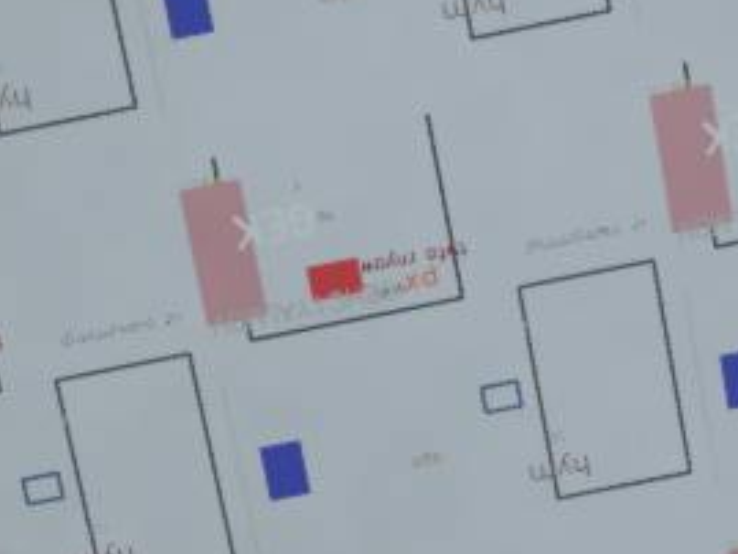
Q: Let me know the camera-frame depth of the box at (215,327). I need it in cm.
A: Roughly 20 centimetres
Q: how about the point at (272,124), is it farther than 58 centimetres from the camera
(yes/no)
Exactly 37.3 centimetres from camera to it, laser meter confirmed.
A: No
